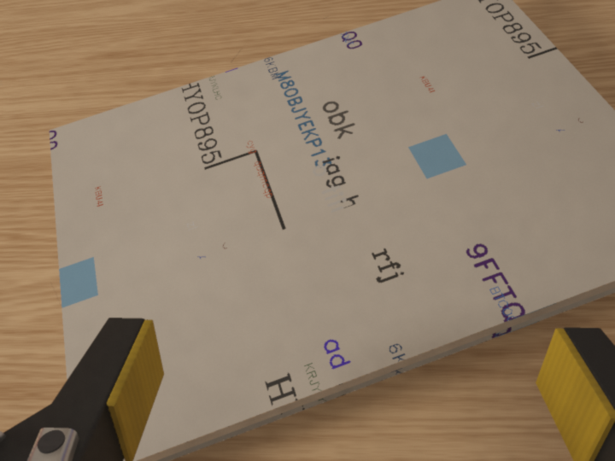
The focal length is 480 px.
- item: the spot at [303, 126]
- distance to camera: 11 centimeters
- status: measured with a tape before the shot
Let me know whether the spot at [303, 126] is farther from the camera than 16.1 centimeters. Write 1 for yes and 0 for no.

0

